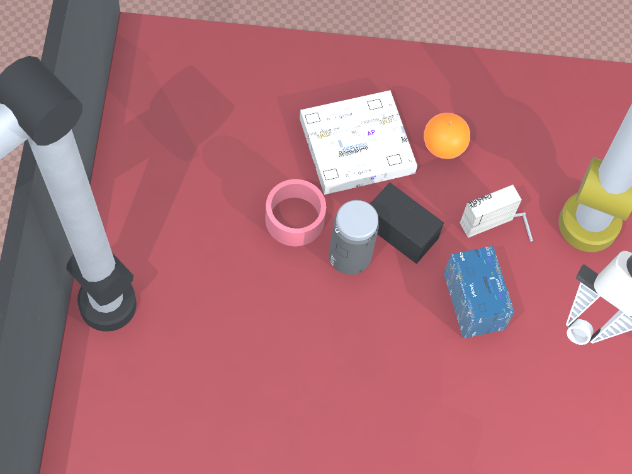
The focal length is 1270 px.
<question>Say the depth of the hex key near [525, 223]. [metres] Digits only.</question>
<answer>1.99</answer>
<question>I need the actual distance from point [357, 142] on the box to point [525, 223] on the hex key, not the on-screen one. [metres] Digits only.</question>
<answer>0.29</answer>
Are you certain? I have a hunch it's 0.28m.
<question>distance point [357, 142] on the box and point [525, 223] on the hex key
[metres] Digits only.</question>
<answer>0.29</answer>
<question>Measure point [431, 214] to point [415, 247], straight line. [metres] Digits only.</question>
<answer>0.06</answer>
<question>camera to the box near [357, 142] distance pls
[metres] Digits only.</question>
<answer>2.01</answer>
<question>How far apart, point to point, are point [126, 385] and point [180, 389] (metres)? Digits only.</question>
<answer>0.08</answer>
